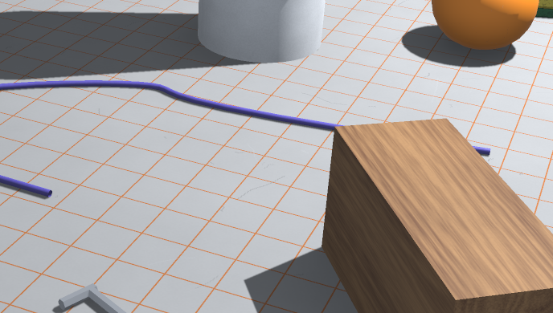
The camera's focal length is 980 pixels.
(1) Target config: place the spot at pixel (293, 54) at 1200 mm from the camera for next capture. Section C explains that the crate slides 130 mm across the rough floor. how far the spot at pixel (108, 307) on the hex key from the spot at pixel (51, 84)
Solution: They're about 196 mm apart.
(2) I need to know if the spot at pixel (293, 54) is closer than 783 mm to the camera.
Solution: yes
